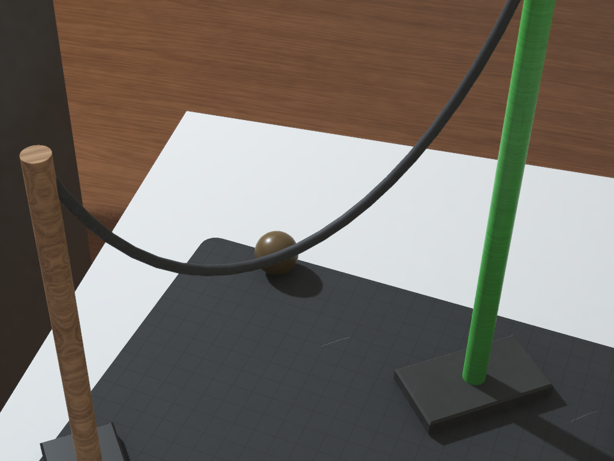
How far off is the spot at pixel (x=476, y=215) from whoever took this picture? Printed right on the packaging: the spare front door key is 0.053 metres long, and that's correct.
Approximately 1.112 metres.
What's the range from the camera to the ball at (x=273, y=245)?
Approximately 1.005 metres.
